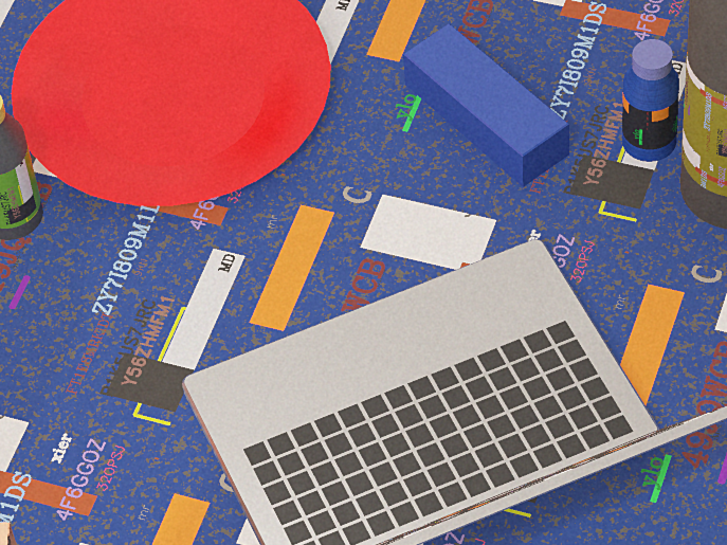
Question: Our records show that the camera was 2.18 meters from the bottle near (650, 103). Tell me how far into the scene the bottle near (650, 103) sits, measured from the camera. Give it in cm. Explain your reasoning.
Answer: Depth ≈ 218.0 cm, as given
There's nothing to calculate: the depth is 218.0 cm.
